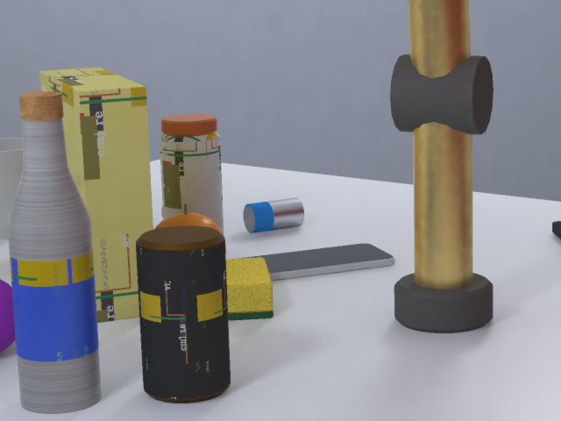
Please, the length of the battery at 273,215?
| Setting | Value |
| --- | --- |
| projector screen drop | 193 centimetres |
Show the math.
Distance from the camera: about 159.8 cm
Edges: (243, 219), (303, 211)
Apparent size = sqrt((303 - 243)^2 + (219 - 211)^2) = 61 px
Focal length: about 1430 px
True size = distance from the camera * apparent size / focal length = 159.8 * 61 / 1430 = 6.8 cm
